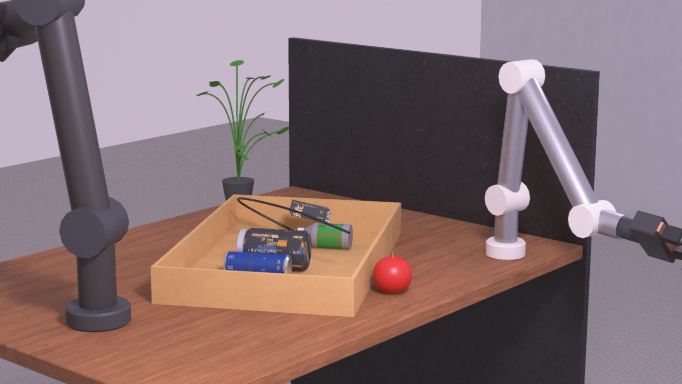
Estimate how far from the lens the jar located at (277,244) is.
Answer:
The camera sees the jar located at (277,244) at a depth of 2.75 m.
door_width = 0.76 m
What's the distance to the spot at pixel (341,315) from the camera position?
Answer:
Seen from the camera, the spot at pixel (341,315) lies at a depth of 2.51 m.
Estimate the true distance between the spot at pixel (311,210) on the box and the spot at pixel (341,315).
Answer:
The spot at pixel (311,210) on the box and the spot at pixel (341,315) are 0.48 m apart.
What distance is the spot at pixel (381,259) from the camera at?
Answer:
Seen from the camera, the spot at pixel (381,259) lies at a depth of 2.64 m.
